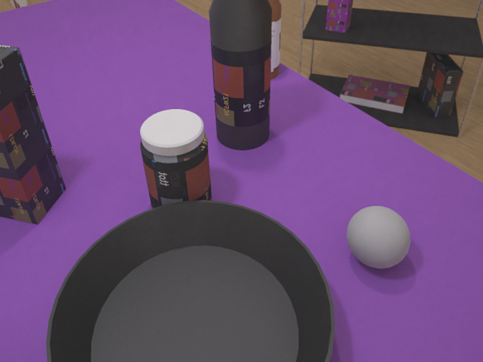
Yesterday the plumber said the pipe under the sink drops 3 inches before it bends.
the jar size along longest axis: 4 inches
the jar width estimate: 3 inches
